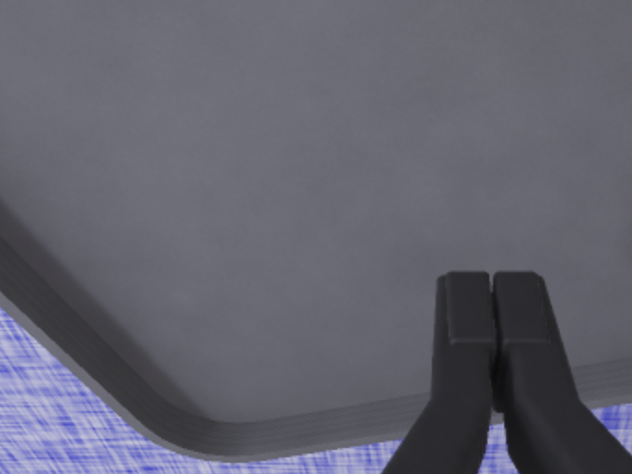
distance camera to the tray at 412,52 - 16 cm
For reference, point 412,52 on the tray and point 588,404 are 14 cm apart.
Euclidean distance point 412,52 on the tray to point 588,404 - 14 cm
